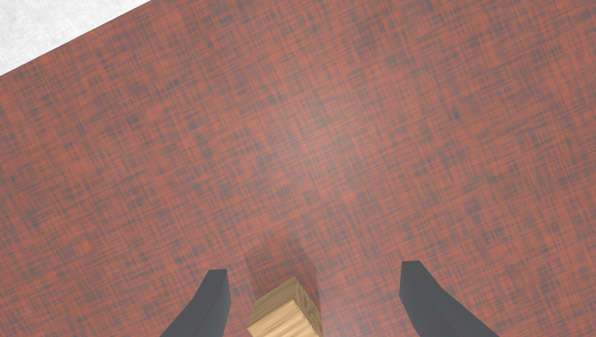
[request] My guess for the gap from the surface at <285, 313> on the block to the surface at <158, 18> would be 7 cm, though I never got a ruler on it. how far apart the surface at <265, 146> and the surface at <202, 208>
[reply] 7.5 cm
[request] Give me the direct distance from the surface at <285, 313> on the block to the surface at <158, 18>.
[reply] 24.9 cm
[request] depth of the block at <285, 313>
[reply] 21.1 cm
